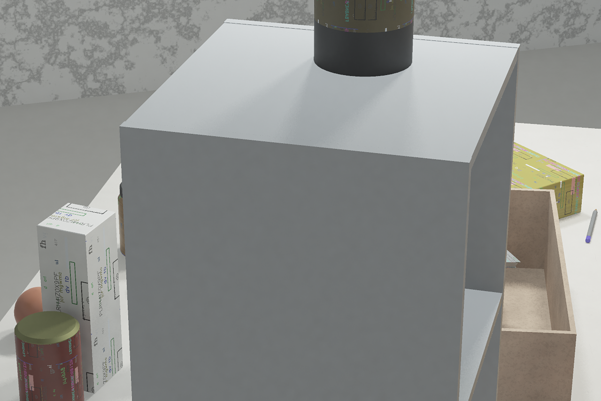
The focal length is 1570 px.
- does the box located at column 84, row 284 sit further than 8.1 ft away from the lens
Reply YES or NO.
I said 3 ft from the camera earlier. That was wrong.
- NO
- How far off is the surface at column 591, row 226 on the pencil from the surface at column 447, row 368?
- 3.5 ft
